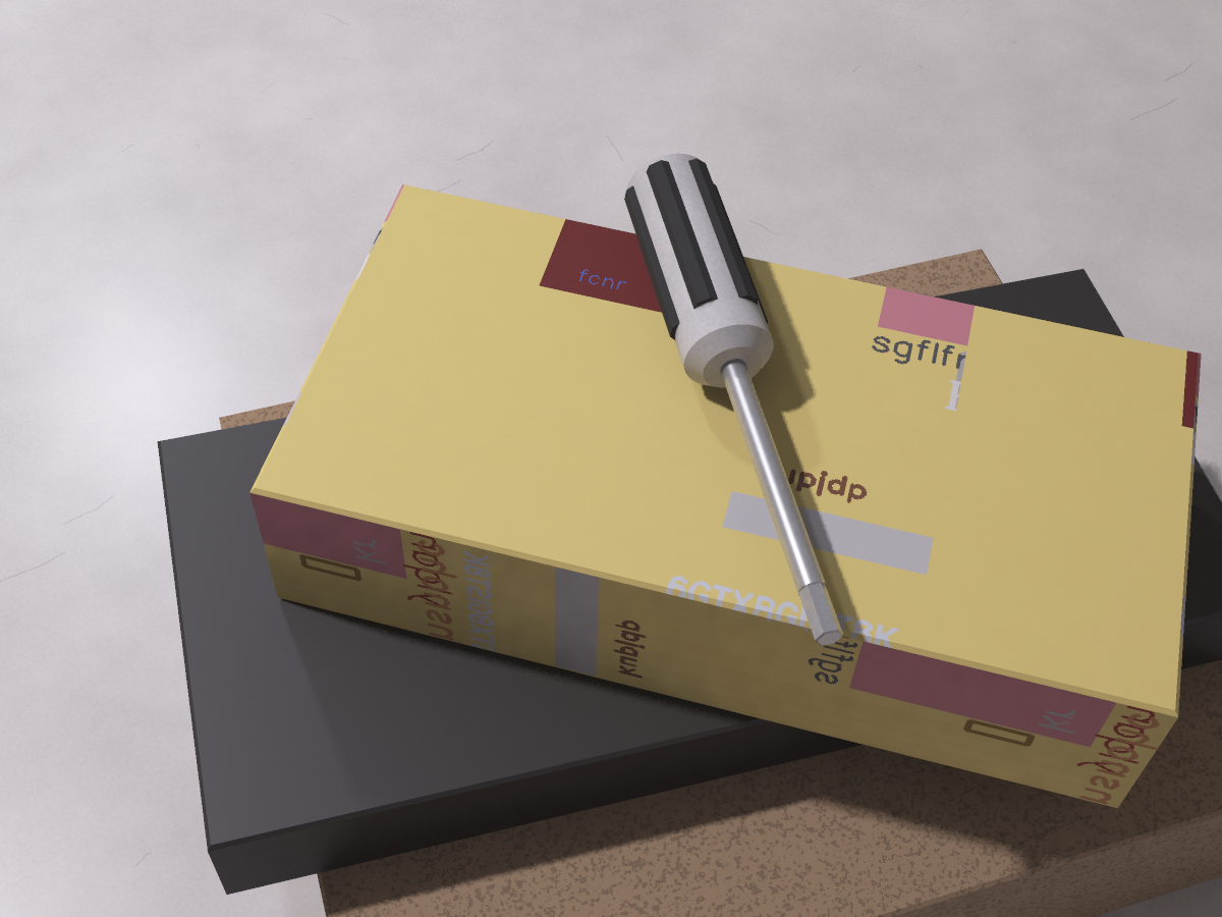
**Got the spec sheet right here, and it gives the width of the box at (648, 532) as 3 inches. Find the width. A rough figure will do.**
3 inches

